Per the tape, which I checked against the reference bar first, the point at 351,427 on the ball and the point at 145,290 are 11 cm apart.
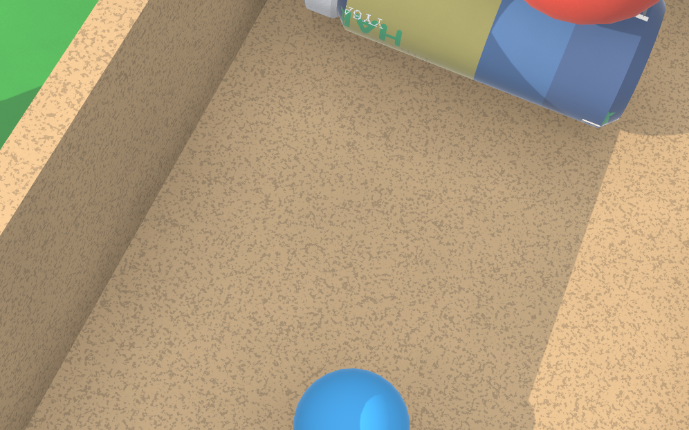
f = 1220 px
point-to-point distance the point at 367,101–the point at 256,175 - 6 cm
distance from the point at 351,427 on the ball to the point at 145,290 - 11 cm
